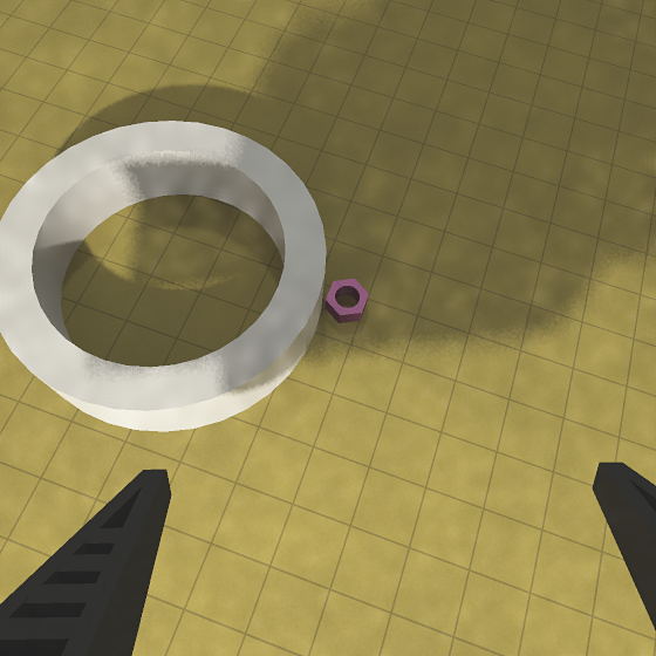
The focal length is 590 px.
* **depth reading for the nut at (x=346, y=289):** 20.1 centimeters
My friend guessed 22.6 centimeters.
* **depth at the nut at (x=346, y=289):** 20.1 centimeters
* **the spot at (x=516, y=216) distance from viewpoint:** 22.1 centimeters
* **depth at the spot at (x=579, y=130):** 23.9 centimeters
